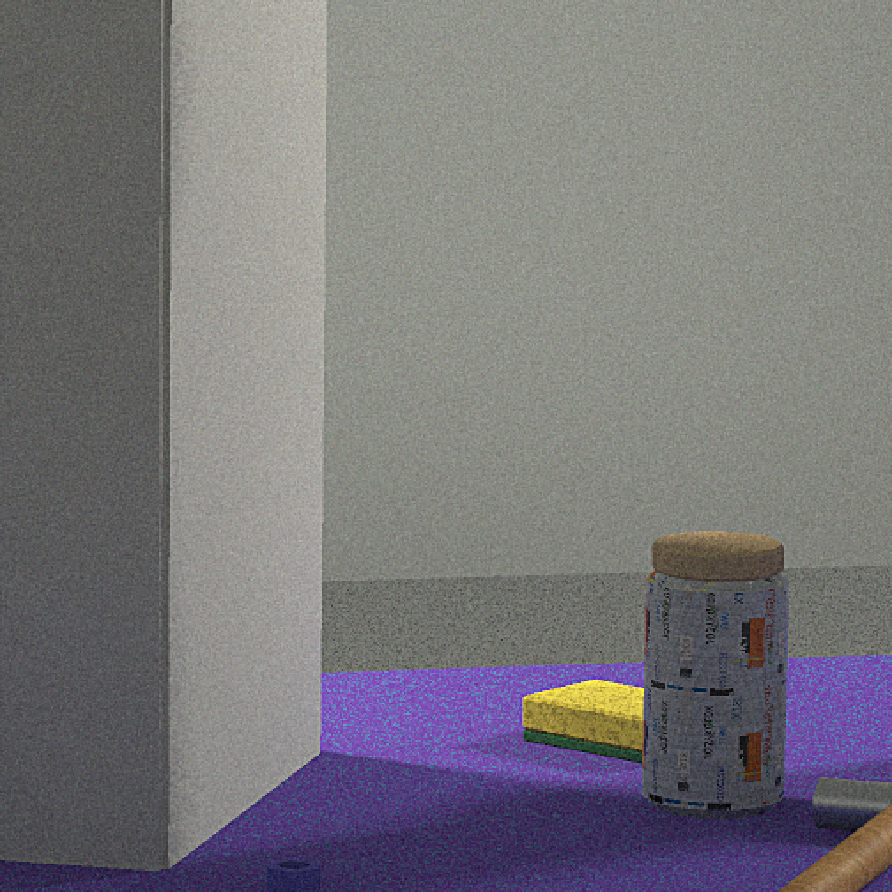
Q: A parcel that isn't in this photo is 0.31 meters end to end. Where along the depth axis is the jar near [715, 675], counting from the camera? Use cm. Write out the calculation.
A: Physical span ≈ 15.1 cm
Endpoints: (713, 817), (718, 532)
Span in the image = √((718 - 713)² + (817 - 532)²) = 285 px
Focal length ≈ 6050 px
Distance from the camera = focal length × physical span / span in the image = 6050 × 15.1 / 285 = 320.5 cm
